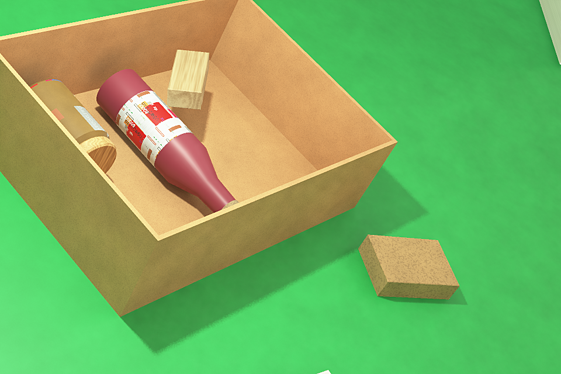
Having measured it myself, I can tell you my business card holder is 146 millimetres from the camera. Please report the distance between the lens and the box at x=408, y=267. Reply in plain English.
It's roughly 1255 millimetres from the lens.

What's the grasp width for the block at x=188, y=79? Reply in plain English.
About 44 millimetres.

